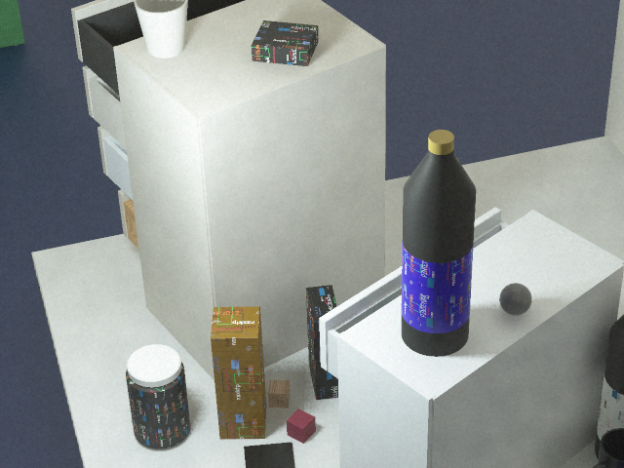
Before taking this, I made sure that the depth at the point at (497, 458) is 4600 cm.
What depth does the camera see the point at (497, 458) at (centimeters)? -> About 203 cm, going by the photo. Is 4600 cm a typo?
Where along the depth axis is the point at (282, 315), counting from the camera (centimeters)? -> about 233 cm
